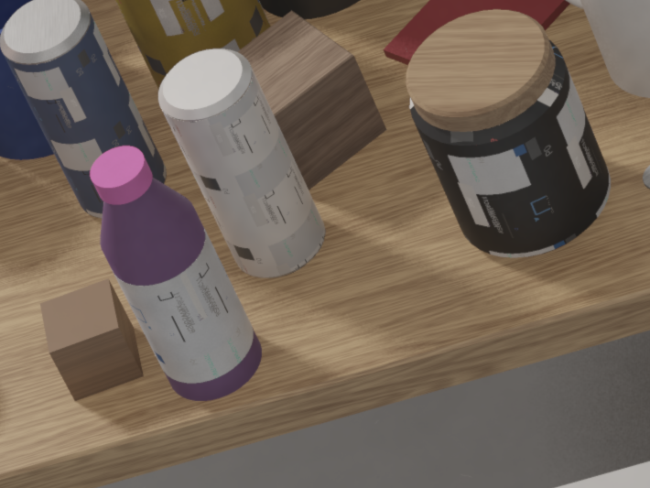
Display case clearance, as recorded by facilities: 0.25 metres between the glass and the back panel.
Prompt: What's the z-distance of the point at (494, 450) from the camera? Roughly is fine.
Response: 3.5 metres.

